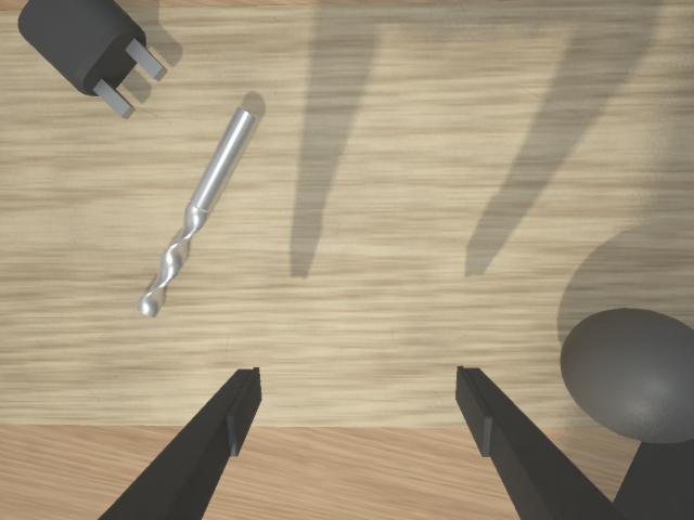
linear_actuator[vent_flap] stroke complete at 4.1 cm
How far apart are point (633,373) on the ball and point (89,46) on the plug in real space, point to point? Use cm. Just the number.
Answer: 24.4
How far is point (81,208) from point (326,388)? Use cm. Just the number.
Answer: 15.4
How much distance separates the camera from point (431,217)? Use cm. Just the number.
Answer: 16.4
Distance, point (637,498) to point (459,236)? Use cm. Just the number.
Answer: 51.6
